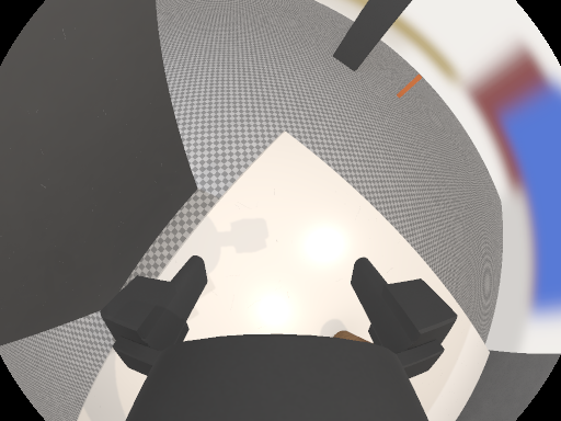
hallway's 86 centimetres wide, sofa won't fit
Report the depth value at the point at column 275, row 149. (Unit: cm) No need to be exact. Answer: Approximately 23 centimetres
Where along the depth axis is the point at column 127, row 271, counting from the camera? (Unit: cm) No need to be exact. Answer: Approximately 71 centimetres
